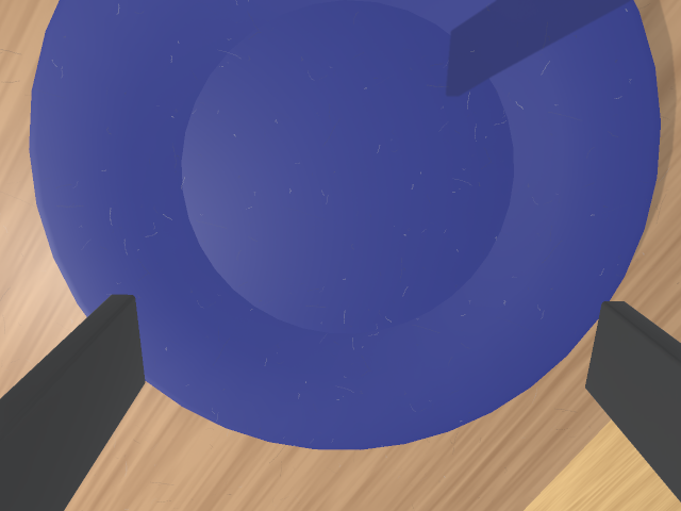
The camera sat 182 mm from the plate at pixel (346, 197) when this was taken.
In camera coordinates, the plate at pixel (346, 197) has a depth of 182 mm.
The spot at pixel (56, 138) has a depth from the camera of 160 mm.
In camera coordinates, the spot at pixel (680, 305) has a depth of 205 mm.
